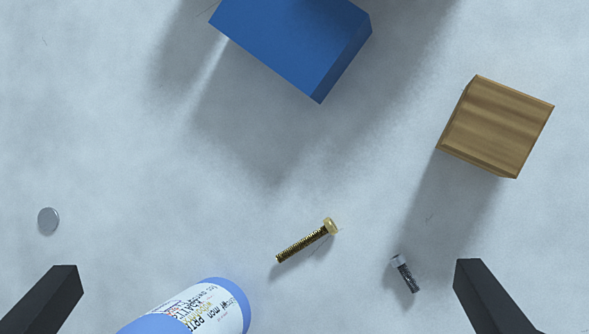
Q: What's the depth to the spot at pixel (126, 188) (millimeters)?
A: 304 millimeters.
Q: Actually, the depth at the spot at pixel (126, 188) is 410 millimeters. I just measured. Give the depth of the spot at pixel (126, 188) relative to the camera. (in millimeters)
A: 410 millimeters.
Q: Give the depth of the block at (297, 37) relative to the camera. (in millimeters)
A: 322 millimeters.
